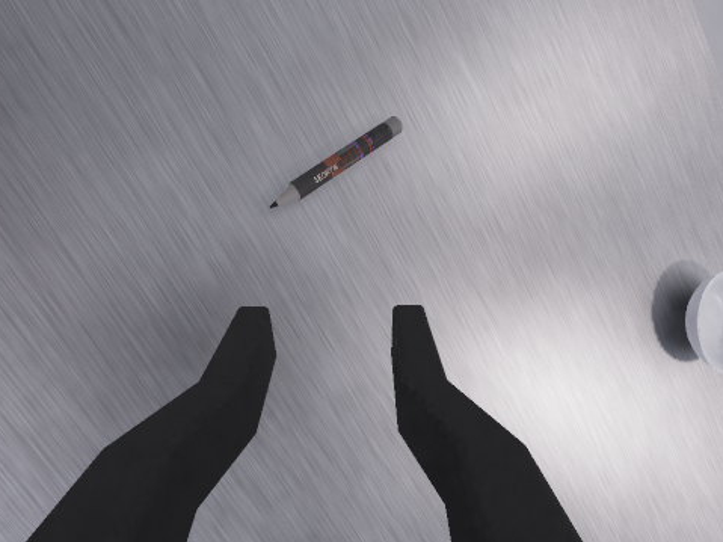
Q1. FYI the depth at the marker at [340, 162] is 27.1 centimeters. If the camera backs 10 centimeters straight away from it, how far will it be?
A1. 37.1 centimeters

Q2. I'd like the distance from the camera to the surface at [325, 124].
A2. ~28.2 centimeters

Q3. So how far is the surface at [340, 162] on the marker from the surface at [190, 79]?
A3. ~10.6 centimeters

